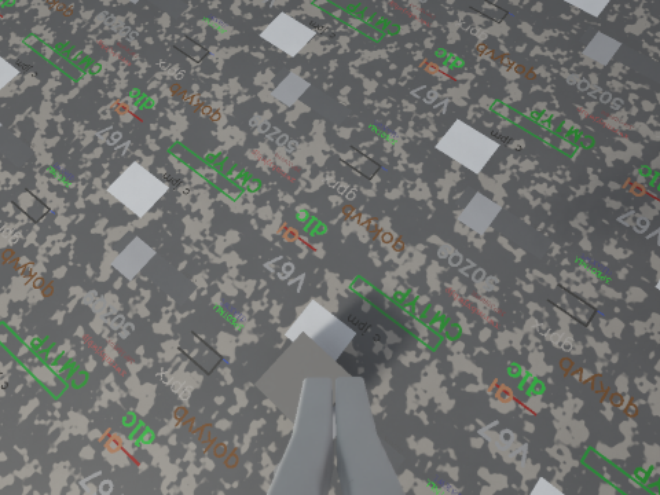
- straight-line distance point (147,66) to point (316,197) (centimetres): 18
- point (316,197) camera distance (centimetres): 32.9
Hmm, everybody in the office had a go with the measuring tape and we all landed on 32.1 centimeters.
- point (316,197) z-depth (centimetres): 32.1
